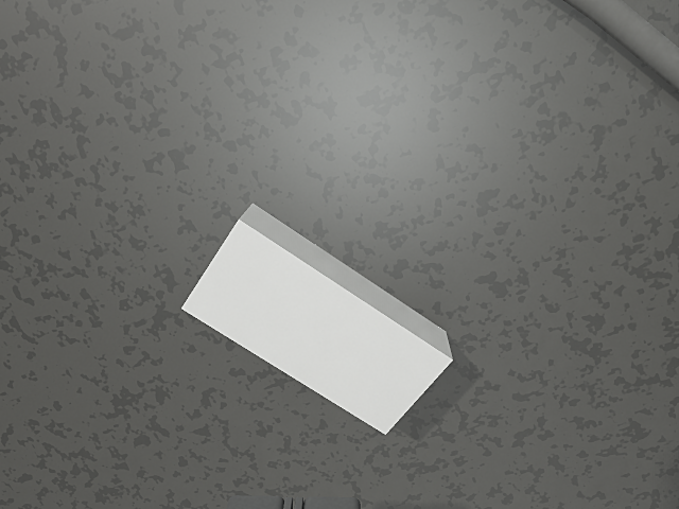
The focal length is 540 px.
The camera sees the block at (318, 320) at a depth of 12.6 cm.
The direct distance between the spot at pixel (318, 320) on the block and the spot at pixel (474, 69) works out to 6.7 cm.
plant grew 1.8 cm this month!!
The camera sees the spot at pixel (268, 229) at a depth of 12.5 cm.
